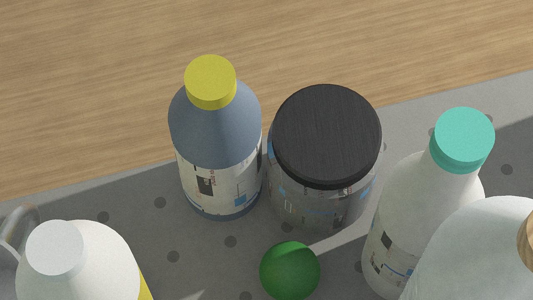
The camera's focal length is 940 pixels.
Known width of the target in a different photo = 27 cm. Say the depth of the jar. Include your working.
True size ~ 7.5 cm
Edge pixels: (267, 158), (381, 158)
Size in the image = 381 - 267 = 114 px
Depth = focal length * true size / size in the image = 940 * 7.5 / 114 = 61.8 cm
